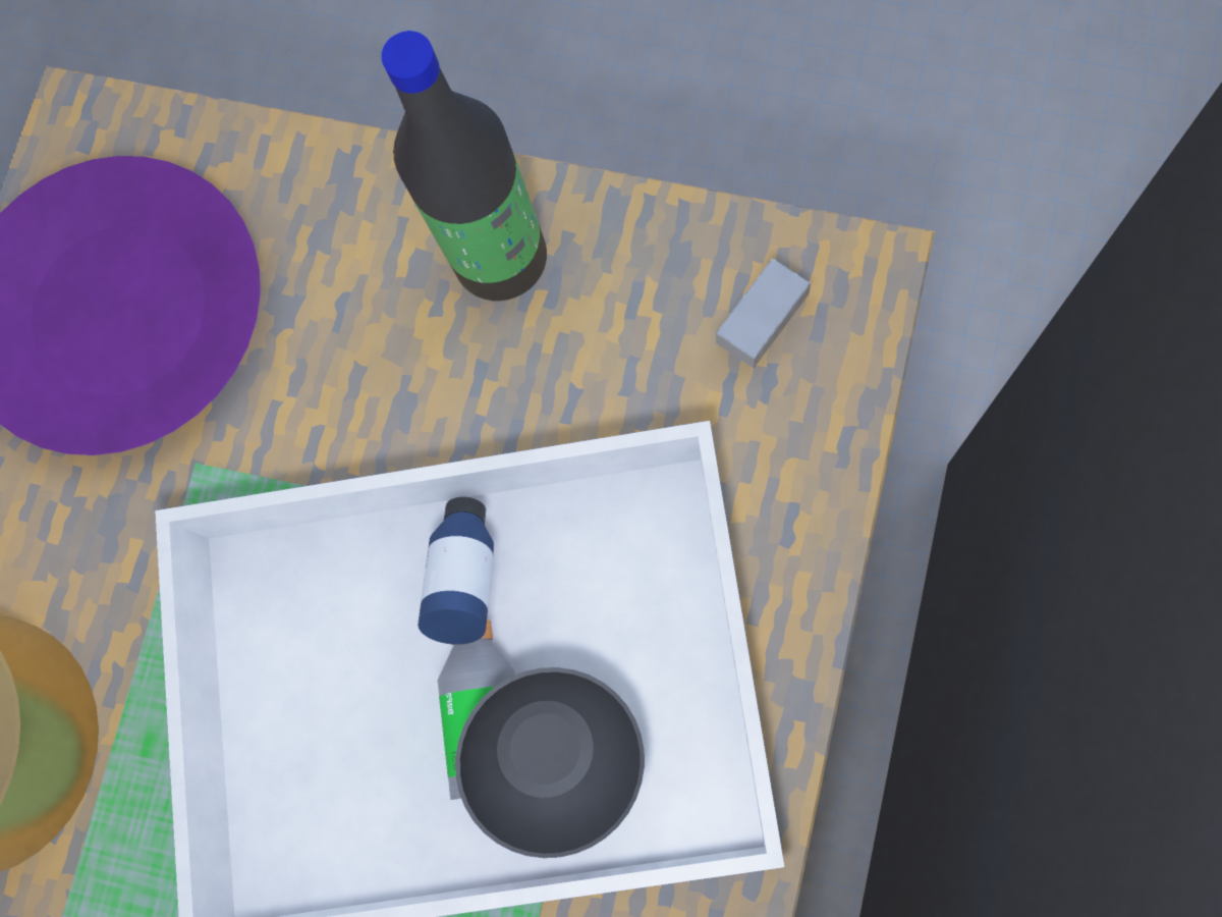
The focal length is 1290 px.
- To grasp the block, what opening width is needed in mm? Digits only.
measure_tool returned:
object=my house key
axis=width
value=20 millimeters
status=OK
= 39
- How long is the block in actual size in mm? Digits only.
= 78
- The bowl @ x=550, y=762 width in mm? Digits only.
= 123
